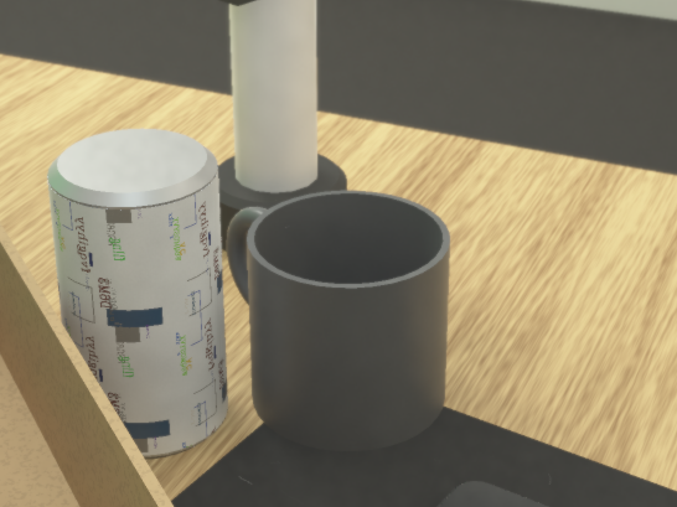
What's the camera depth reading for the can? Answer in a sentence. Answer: The z-distance from the camera to the can is 558 mm.
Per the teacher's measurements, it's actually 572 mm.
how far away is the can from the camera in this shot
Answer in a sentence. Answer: The range from the camera to the can is 572 mm.
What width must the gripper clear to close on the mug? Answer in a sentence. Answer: Measured across, the mug comes to 83 mm.
